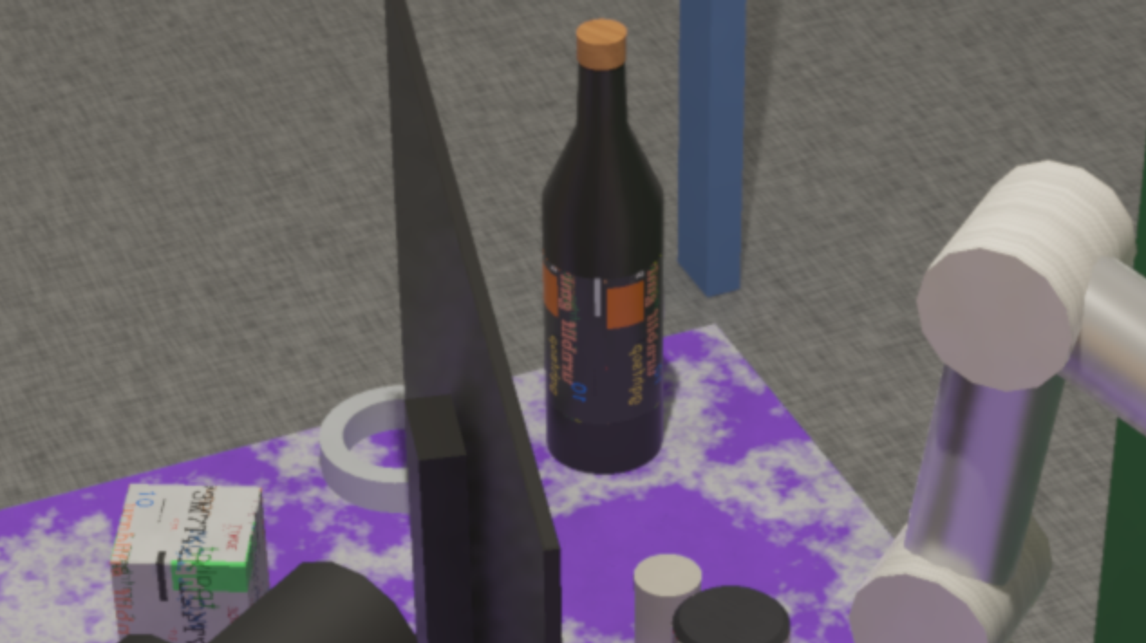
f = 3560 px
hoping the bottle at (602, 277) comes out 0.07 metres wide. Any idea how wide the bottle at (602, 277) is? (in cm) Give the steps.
Depth ≈ 219.5 cm
Endpoints: (543, 247), (662, 247)
Size in the image = 662 - 543 = 119 px
True size = depth × size in the image / focal length = 219.5 × 119 / 3560 = 7.3 cm
